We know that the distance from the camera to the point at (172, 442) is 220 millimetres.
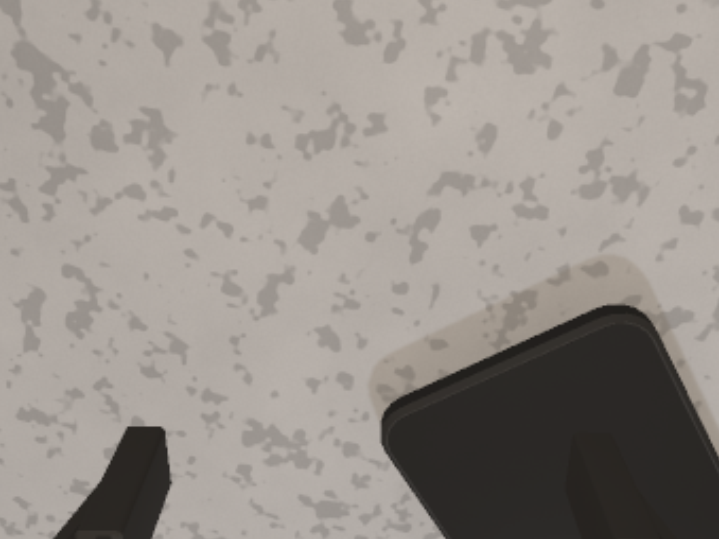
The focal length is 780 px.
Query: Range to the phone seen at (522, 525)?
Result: 215 millimetres from the camera.
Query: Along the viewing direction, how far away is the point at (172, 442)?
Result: 220 millimetres from the camera.
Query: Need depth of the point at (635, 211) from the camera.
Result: That's 185 millimetres.
